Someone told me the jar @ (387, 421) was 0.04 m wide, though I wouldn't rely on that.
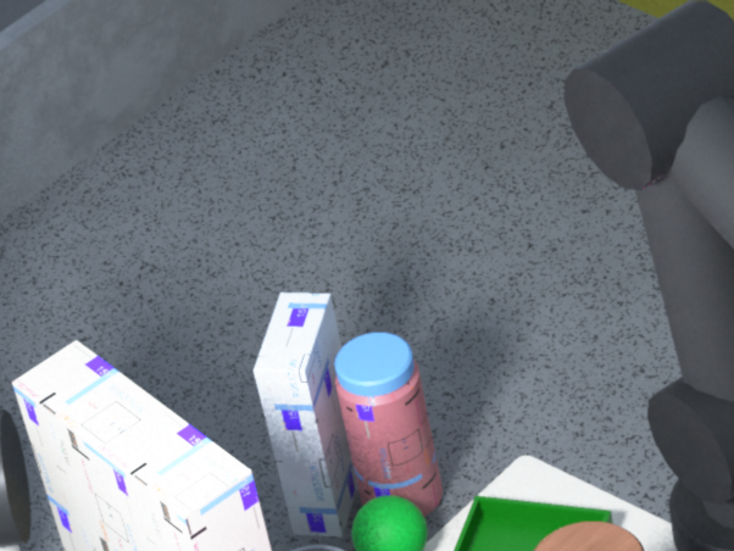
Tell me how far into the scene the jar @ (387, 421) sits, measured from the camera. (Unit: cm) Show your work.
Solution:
Real span ≈ 6.1 cm
Edges: (346, 434), (427, 418)
Span in the image = √((427 − 346)² + (434 − 418)²) = 83 px
Focal length ≈ 3280 px
Distance from the camera = focal length × real span / span in the image = 3280 × 6.1 / 83 = 241.1 cm
